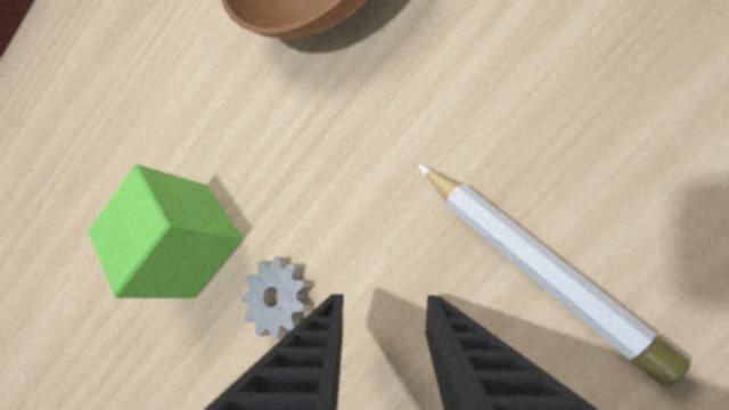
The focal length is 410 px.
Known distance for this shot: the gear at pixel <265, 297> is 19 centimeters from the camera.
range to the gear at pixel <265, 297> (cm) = 19
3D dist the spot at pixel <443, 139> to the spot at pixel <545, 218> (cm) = 5.1
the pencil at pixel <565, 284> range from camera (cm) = 12.9
